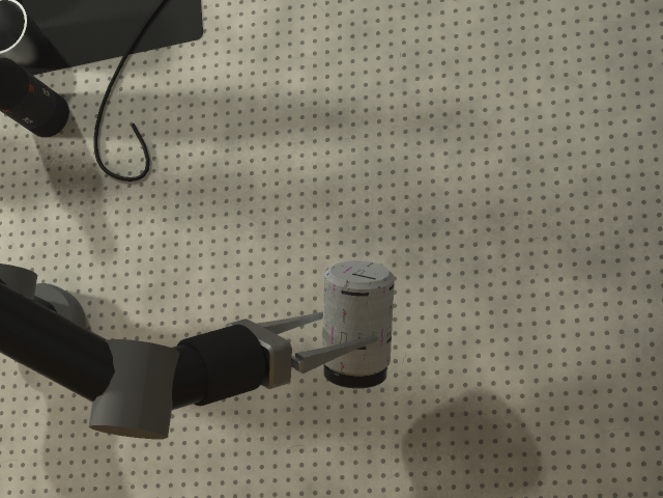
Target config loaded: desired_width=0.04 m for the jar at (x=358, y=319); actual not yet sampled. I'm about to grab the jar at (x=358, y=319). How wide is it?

Approximately 0.07 m.

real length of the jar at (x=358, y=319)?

0.14 m.

